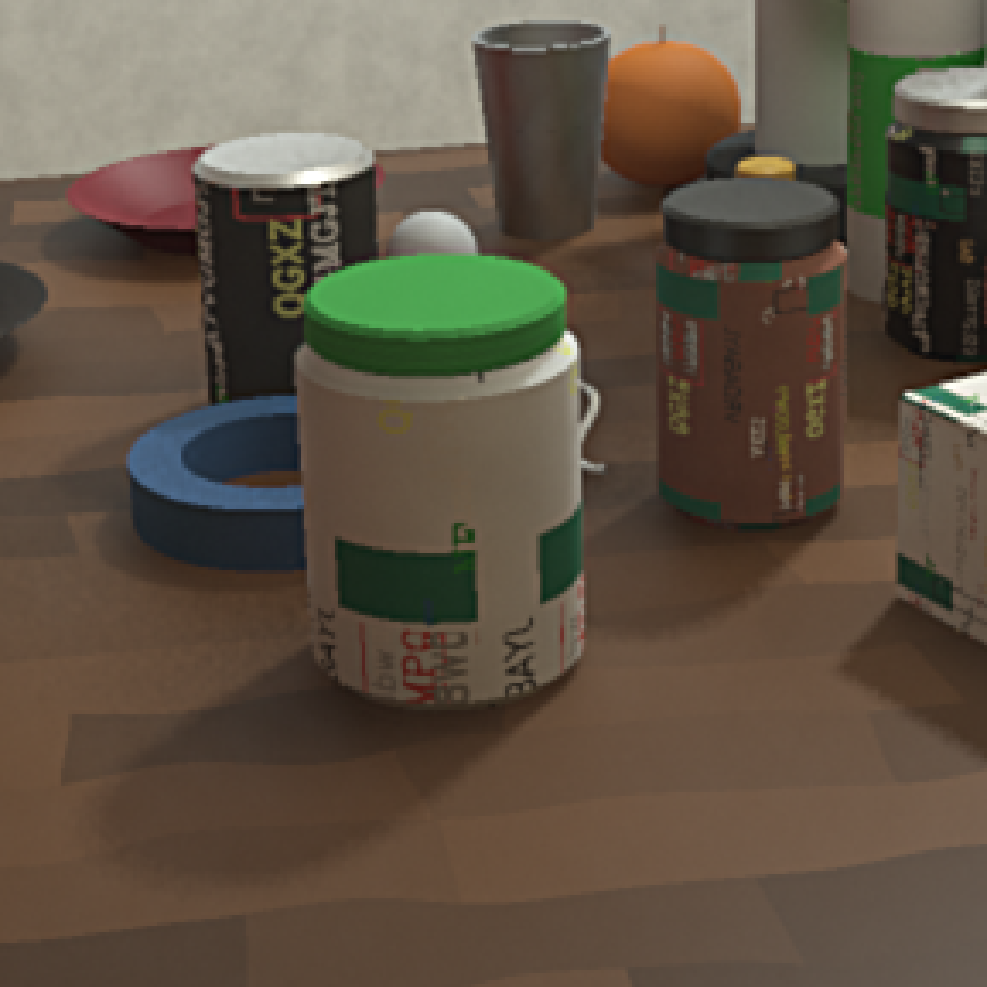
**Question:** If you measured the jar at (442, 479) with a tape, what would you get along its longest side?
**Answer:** 14 cm

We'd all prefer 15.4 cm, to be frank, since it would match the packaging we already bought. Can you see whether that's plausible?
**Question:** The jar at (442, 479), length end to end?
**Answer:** 14 cm

